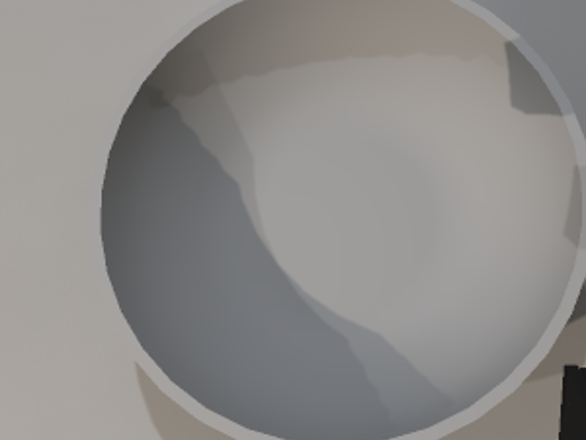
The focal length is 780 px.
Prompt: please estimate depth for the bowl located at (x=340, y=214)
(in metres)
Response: 0.221

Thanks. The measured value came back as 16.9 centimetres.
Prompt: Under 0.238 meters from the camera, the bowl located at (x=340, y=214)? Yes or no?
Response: yes

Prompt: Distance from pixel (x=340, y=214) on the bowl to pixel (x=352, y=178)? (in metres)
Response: 0.008

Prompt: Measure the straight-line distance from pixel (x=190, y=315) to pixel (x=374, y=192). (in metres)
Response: 0.046

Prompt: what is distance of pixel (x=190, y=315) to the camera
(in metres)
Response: 0.159

